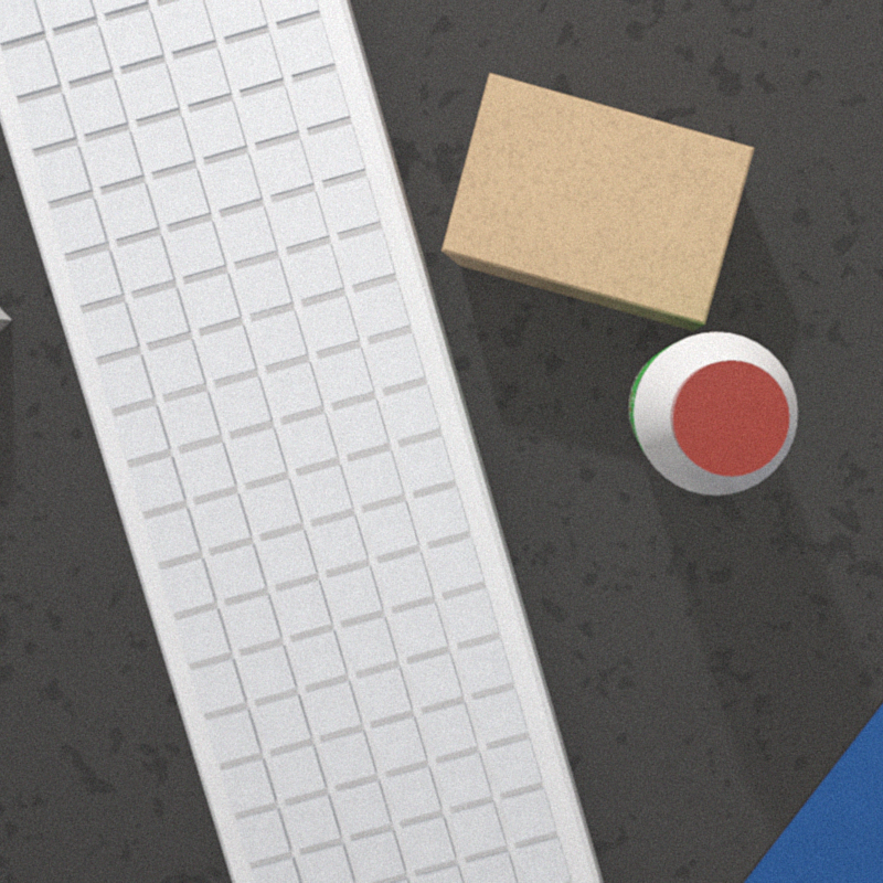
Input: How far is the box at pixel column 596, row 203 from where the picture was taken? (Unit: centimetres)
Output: 37 cm
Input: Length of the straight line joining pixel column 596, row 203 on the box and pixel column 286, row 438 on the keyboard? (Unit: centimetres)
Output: 13.9 cm
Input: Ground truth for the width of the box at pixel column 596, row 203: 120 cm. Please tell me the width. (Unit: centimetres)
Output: It looks closer to 6.2 cm, so I'd double-check that 120 cm.
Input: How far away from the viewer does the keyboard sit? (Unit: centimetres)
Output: 40.5 cm
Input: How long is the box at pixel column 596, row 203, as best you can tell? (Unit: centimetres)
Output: 8.9 cm
